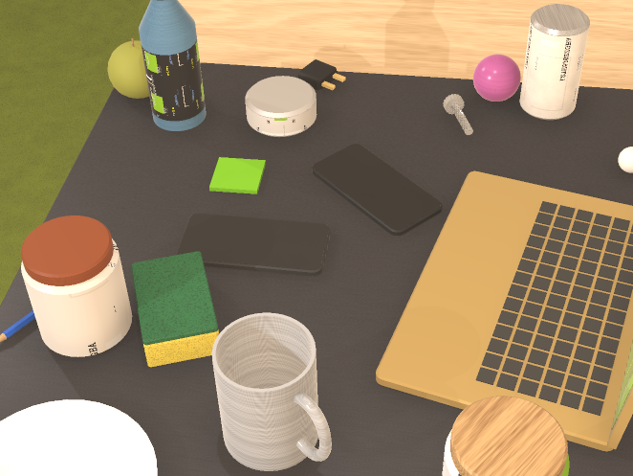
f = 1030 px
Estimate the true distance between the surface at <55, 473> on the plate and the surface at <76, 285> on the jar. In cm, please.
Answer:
16.4
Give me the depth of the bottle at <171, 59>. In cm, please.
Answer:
117.1
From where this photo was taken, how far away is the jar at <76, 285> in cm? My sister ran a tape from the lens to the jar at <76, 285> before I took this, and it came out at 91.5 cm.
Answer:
91.5
